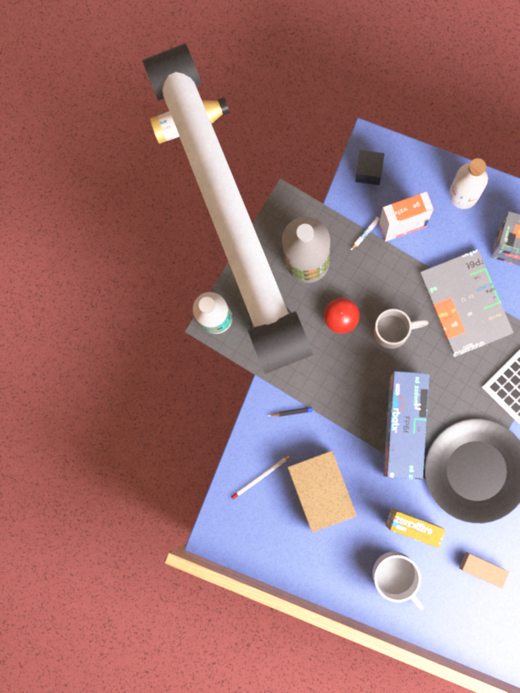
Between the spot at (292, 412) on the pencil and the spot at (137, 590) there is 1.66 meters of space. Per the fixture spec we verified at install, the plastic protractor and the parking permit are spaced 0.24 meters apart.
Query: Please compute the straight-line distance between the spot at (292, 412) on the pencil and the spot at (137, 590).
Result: 1.66 meters
